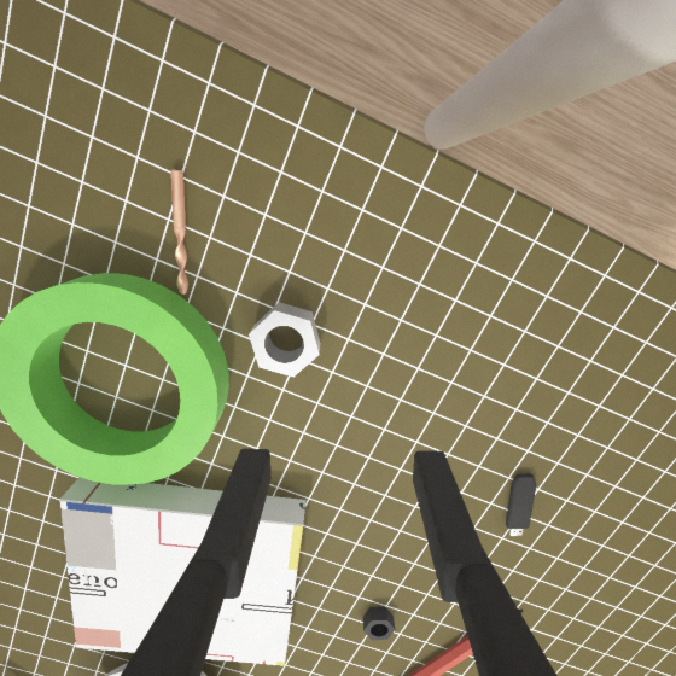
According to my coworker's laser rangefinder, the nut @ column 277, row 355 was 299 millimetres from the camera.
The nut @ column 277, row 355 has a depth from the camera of 299 millimetres.
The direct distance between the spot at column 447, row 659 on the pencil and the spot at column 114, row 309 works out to 443 millimetres.
